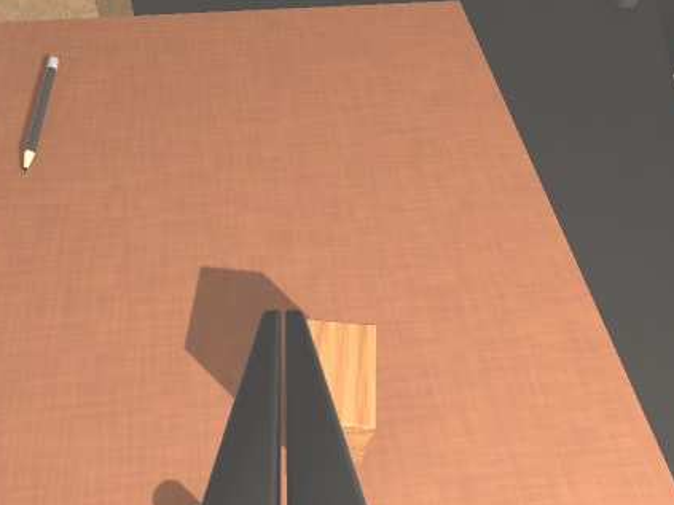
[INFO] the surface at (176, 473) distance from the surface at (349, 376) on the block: 11cm
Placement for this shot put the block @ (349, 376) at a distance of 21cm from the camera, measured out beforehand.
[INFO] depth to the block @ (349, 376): 21cm
